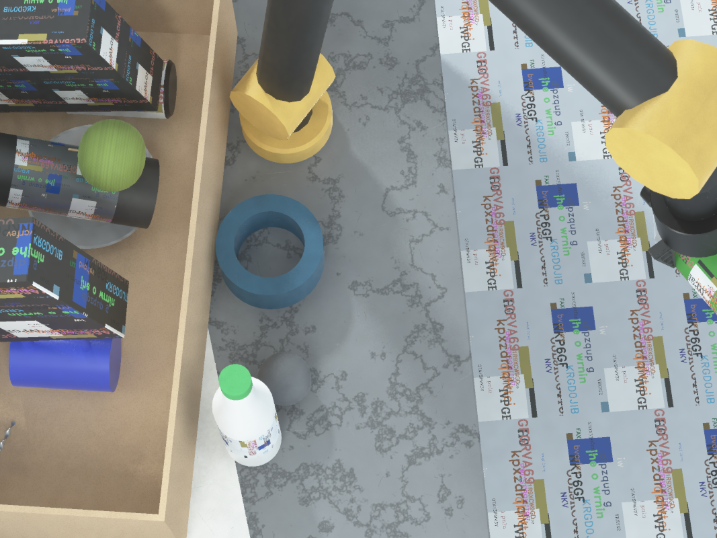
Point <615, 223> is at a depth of 2.56 m.
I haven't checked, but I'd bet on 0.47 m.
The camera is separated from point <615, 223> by 2.56 m.
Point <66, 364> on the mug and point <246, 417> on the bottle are 0.23 m apart.
